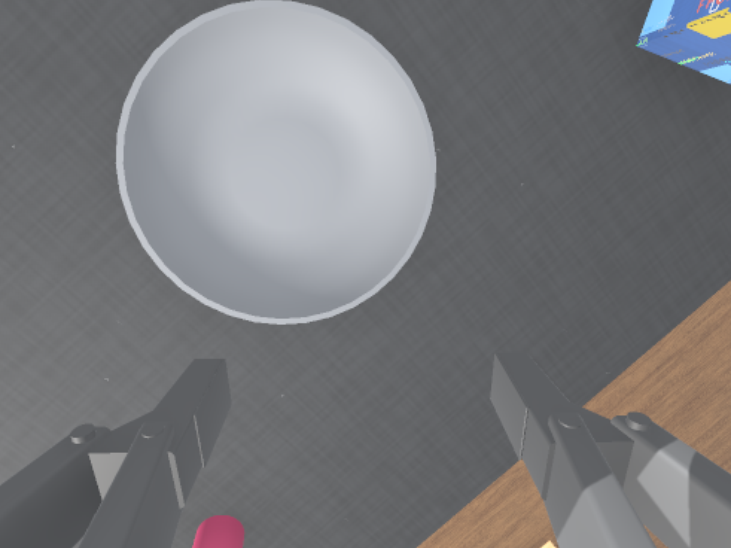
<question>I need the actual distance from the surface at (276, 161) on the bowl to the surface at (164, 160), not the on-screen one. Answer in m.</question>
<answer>0.054 m</answer>
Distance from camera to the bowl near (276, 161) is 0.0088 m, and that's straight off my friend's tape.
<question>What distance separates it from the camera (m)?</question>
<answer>Roughly 0.233 m. The 0.0088 m figure must have the wrong number or unit.</answer>
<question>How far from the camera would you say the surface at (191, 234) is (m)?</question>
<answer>0.223 m</answer>
